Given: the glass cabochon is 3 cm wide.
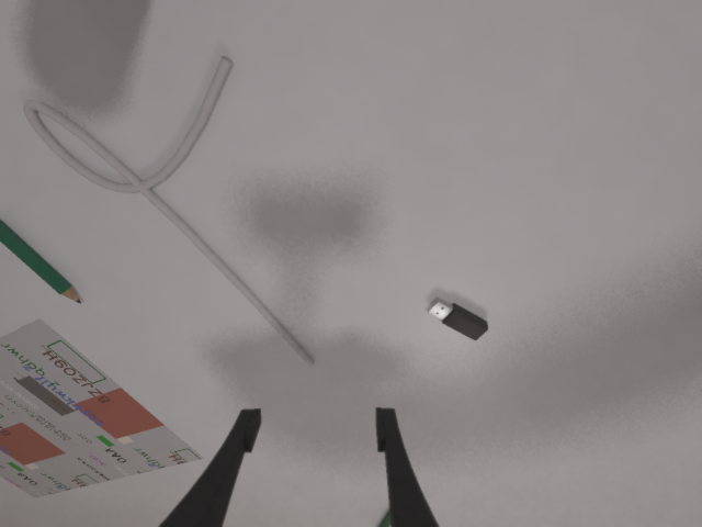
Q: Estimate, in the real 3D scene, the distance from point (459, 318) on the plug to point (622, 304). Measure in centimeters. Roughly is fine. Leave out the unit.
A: 10
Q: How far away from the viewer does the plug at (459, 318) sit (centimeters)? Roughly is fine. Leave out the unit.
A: 29
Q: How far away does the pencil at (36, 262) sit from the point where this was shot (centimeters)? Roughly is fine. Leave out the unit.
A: 31
